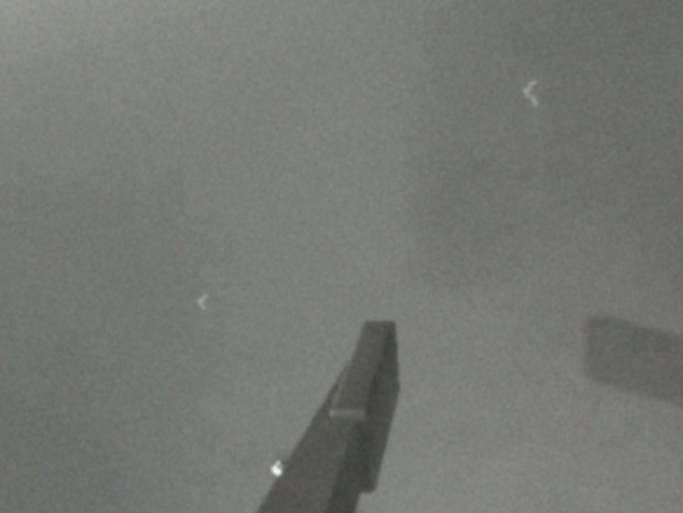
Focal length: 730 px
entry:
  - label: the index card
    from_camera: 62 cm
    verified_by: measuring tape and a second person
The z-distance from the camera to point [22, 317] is 21 cm.
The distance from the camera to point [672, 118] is 13 cm.
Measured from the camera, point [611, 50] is 13 cm away.
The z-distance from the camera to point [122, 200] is 18 cm.
